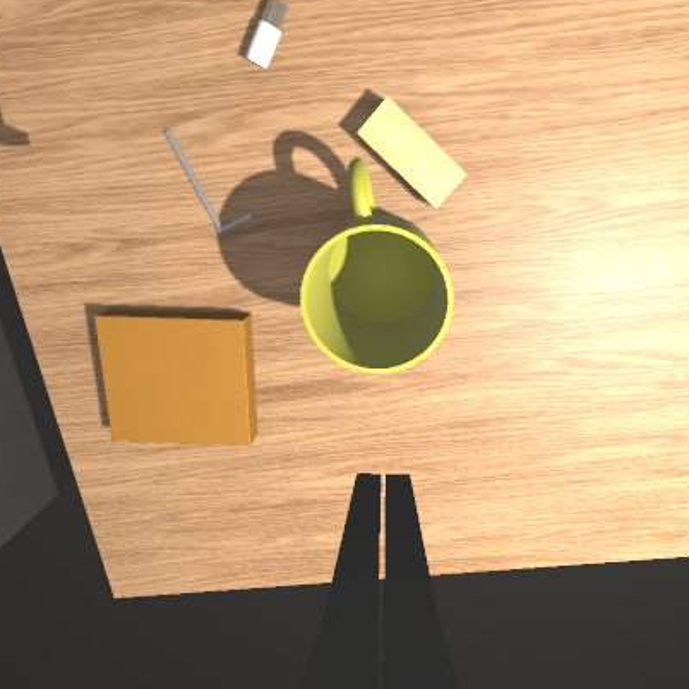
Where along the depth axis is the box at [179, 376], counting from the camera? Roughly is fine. 37 cm
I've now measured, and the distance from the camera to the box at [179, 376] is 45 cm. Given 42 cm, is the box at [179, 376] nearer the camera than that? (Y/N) N
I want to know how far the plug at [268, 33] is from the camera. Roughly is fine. 36 cm
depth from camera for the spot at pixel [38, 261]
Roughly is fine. 46 cm
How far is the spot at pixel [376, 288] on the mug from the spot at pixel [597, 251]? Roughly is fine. 20 cm
